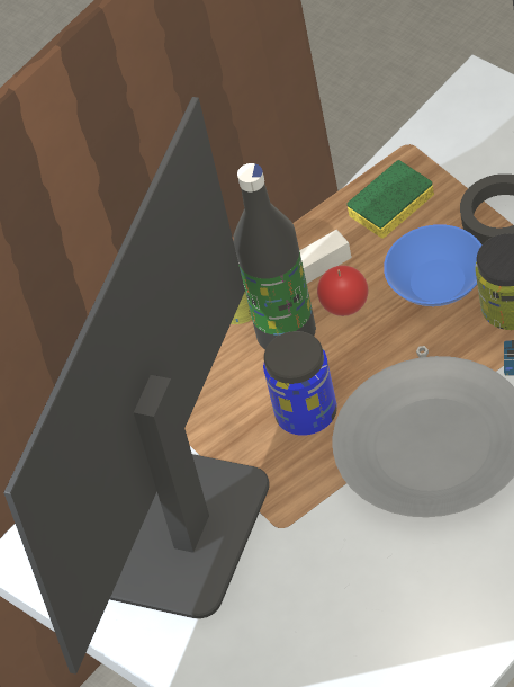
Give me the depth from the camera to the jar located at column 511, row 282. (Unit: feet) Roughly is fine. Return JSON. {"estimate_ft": 12}
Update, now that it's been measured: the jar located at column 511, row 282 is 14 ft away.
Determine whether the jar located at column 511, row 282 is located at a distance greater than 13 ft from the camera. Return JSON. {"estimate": true}
